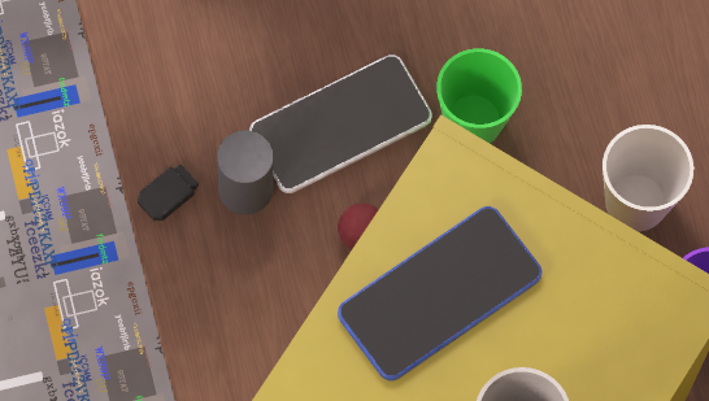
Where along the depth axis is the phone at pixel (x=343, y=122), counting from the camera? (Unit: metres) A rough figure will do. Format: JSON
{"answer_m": 2.6}
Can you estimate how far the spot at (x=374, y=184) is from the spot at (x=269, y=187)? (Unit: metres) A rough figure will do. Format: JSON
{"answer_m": 0.1}
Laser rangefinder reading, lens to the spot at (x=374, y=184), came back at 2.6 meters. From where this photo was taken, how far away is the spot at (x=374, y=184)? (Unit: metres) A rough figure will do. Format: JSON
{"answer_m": 2.6}
